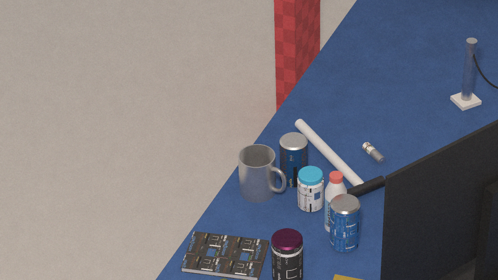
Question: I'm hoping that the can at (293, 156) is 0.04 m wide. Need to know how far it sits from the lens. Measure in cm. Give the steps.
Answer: Physical size ≈ 6.4 cm
Edge pixels: (280, 160), (307, 160)
Size in pixels = 307 - 280 = 27 px
Focal length ≈ 1160 px
Depth = focal length * physical size / size in pixels = 1160 * 6.4 / 27 = 275.0 cm
